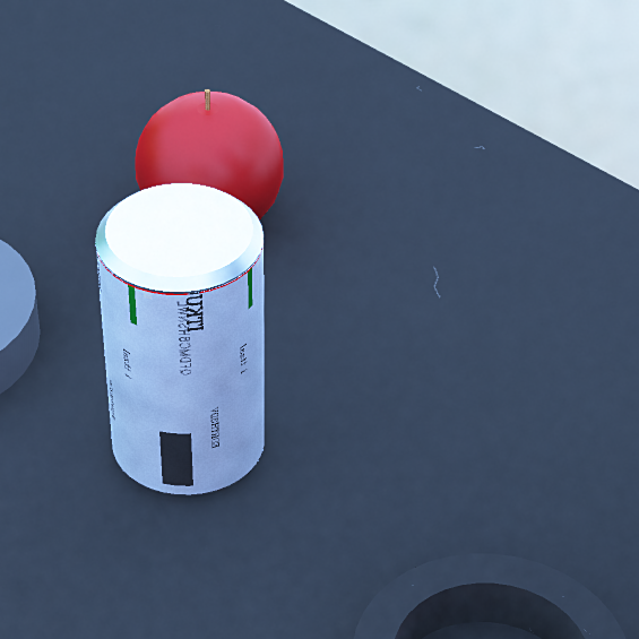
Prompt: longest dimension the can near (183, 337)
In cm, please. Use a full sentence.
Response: The true length of the can near (183, 337), not its pixel size, is 13.2 cm.

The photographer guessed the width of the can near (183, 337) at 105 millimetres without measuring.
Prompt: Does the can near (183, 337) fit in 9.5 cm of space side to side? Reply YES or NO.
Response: YES

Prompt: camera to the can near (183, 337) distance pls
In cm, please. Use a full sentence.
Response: Seen from the camera, the can near (183, 337) lies at a depth of 76.5 cm.

